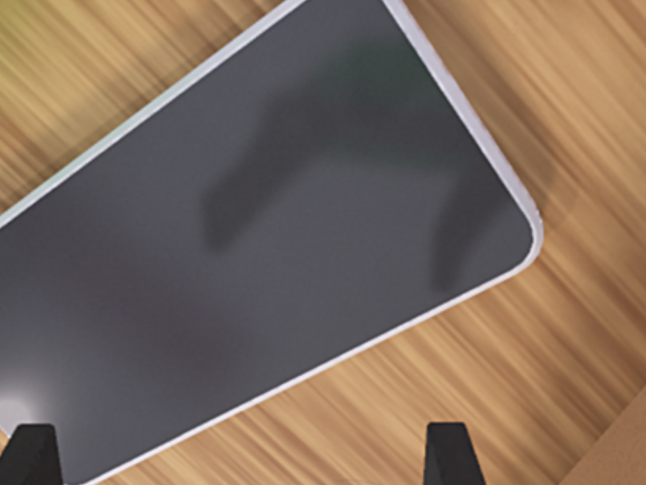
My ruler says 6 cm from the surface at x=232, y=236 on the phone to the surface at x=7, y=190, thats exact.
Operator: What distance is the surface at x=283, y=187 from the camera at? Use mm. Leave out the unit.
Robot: 153
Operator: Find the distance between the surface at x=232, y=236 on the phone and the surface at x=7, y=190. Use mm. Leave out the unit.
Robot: 60
